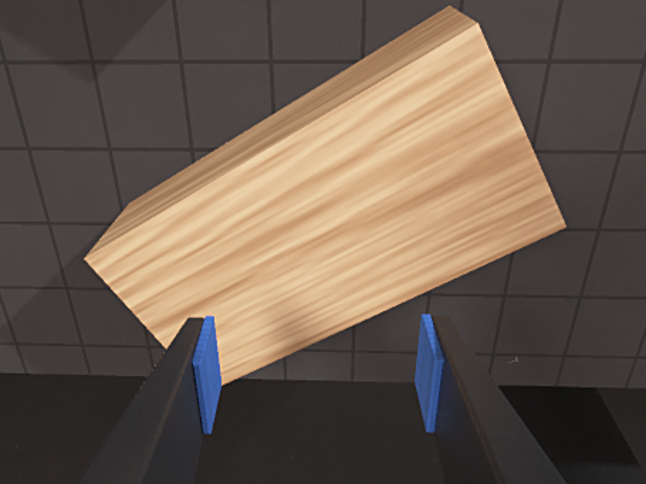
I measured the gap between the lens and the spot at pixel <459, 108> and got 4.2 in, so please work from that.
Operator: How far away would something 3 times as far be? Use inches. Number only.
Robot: 12.6
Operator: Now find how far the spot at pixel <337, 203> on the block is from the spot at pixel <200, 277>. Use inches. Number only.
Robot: 1.4
